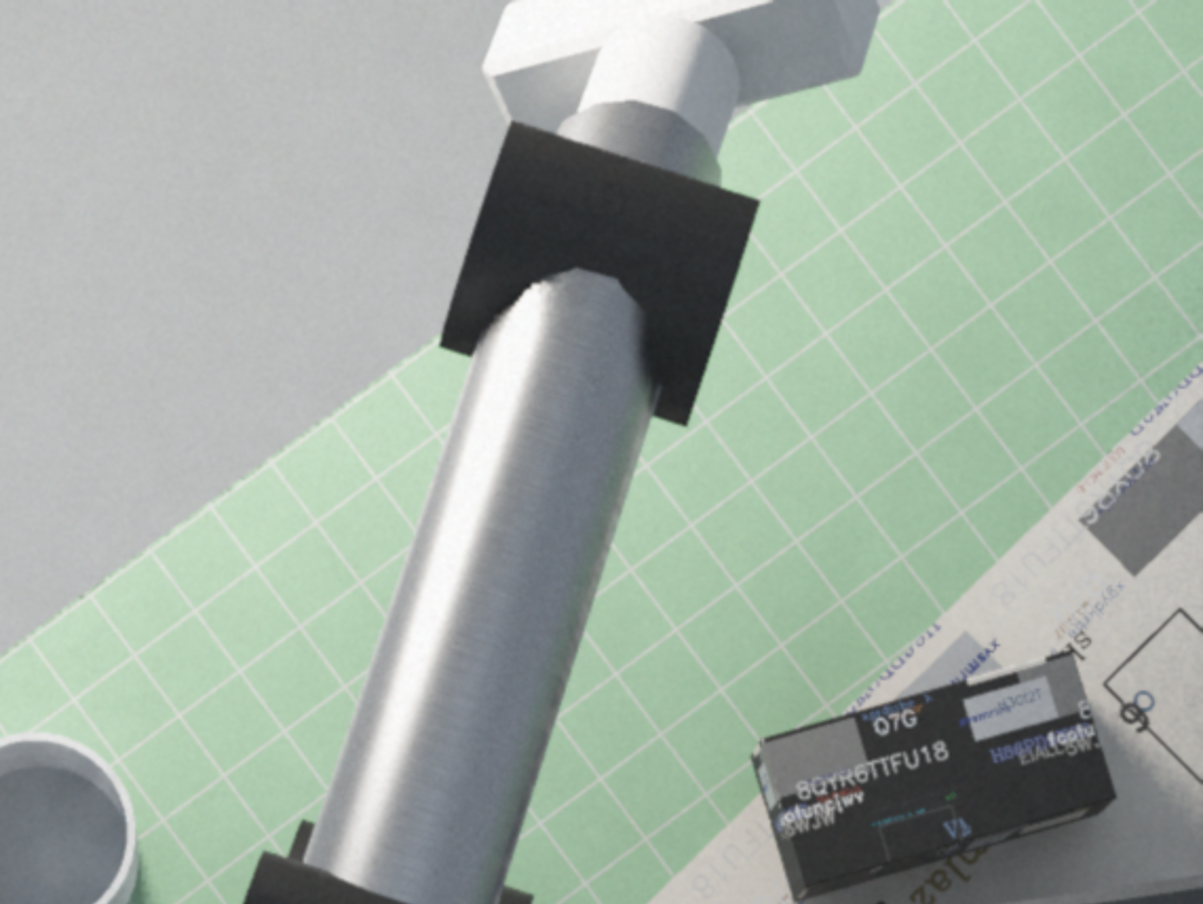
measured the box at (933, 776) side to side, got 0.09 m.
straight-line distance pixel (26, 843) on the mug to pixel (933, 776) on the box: 0.51 m
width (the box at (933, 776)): 0.09 m
